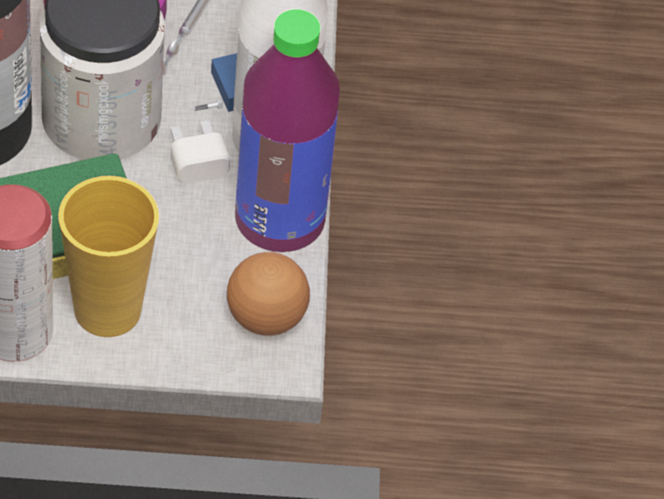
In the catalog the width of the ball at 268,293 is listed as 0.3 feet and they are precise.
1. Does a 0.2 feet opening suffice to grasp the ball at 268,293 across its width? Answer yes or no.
No
